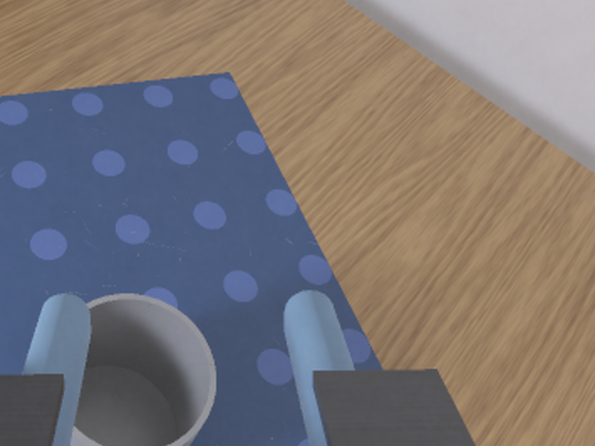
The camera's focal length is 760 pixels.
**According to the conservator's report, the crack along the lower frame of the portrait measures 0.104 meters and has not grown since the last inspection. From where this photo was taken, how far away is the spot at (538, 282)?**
Approximately 0.59 meters.

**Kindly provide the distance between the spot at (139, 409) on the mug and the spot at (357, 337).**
The distance is about 0.152 meters.

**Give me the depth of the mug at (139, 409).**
Approximately 0.428 meters.

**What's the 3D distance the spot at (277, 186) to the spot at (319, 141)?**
I get 0.064 meters.

